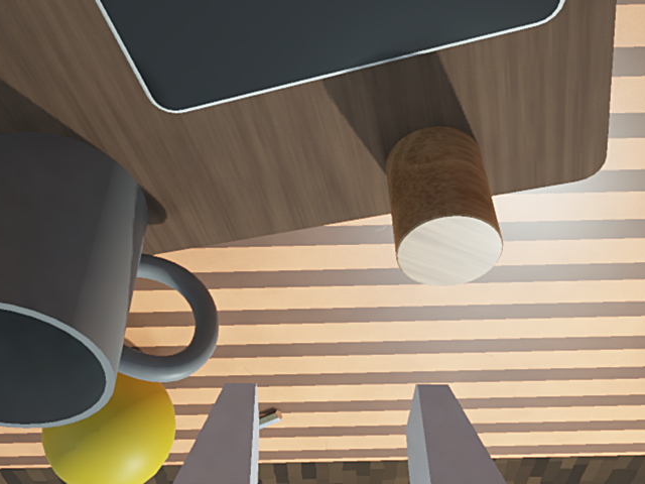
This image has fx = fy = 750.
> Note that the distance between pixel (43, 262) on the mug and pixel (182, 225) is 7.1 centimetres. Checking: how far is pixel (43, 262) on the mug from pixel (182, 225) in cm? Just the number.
7.1
